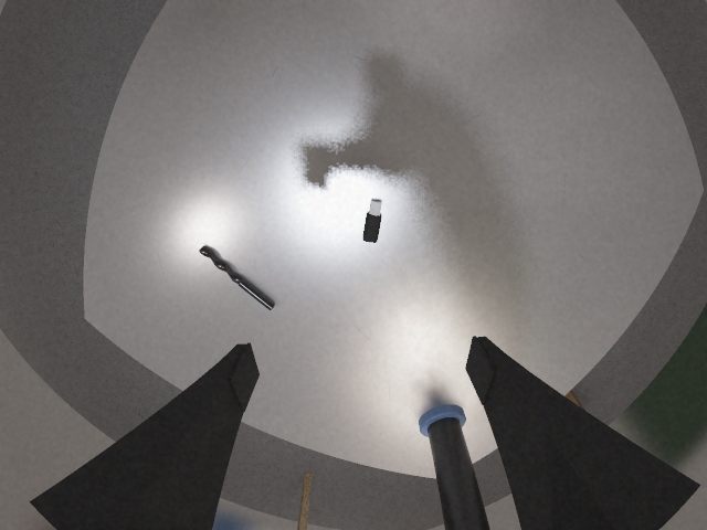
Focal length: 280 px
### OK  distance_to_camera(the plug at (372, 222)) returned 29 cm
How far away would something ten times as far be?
290 cm

